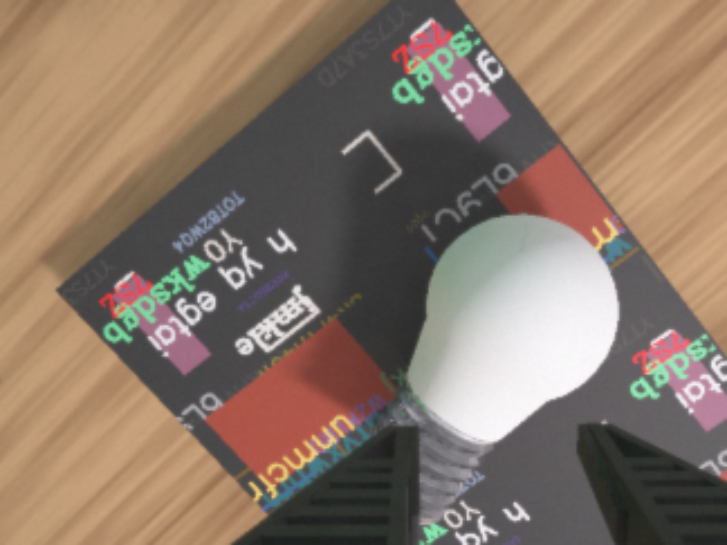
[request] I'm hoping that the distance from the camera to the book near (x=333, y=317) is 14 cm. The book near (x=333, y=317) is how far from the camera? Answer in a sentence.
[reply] The camera sees the book near (x=333, y=317) at a depth of 19 cm.
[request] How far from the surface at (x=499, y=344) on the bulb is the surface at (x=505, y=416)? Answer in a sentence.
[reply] A straight line from the surface at (x=499, y=344) on the bulb to the surface at (x=505, y=416) would be 2 cm long.
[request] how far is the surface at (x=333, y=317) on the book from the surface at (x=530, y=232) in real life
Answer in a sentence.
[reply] A string stretched from the surface at (x=333, y=317) on the book to the surface at (x=530, y=232) would measure 6.1 cm.
